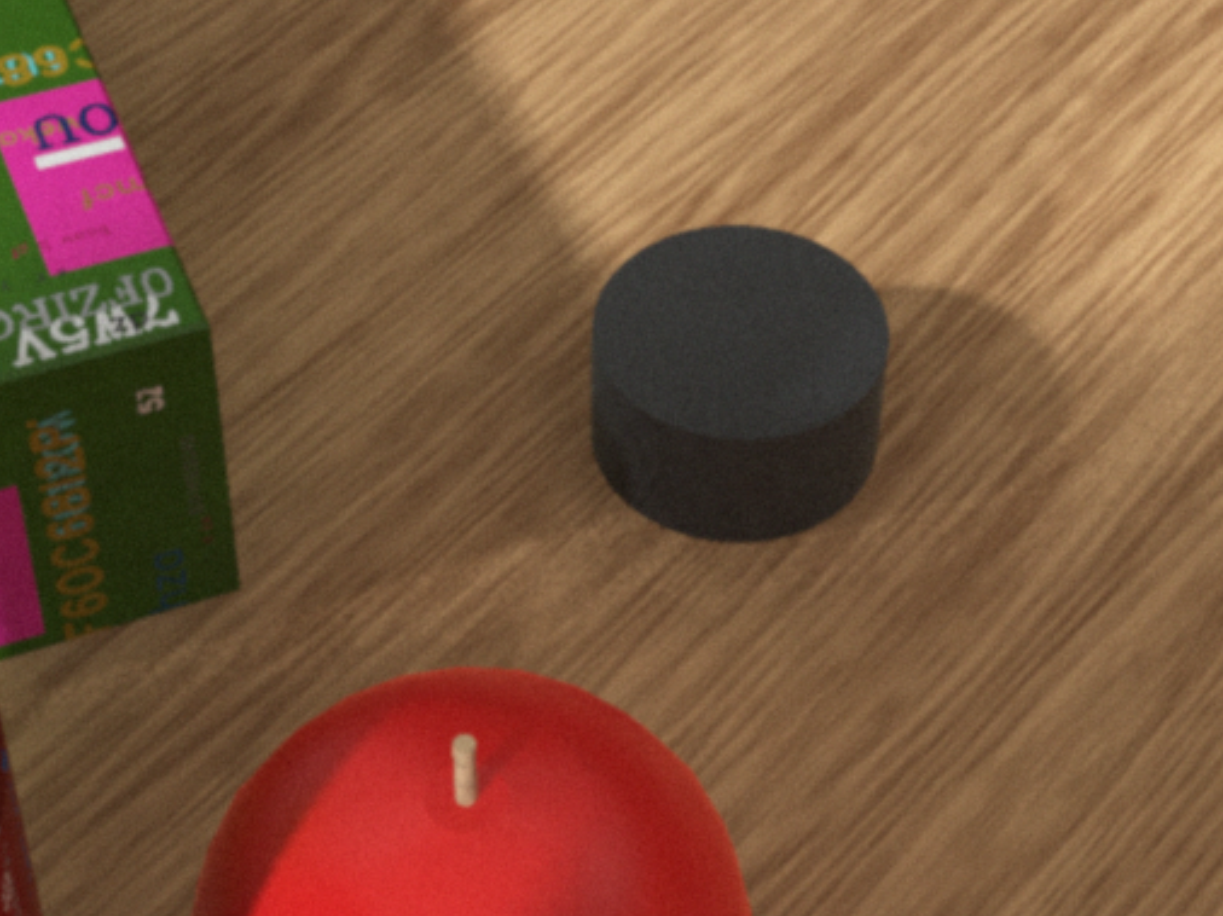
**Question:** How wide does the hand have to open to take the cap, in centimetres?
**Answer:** 4.2

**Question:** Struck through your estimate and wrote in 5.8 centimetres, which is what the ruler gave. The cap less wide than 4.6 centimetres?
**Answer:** no

